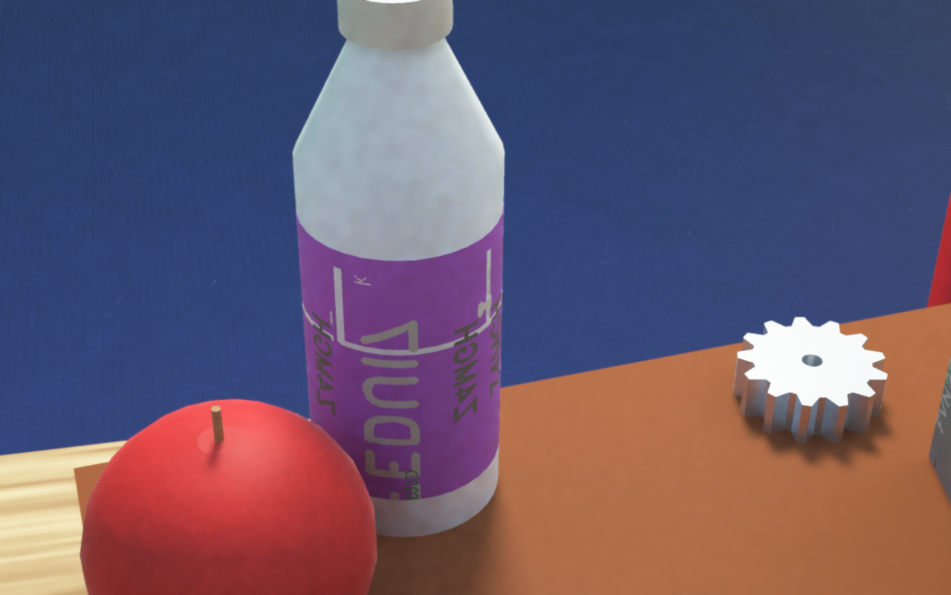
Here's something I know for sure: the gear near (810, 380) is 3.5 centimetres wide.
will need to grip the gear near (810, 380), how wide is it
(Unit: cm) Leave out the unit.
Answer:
3.5
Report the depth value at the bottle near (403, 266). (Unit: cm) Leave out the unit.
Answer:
30.5
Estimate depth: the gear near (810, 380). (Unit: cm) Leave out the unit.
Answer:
37.4
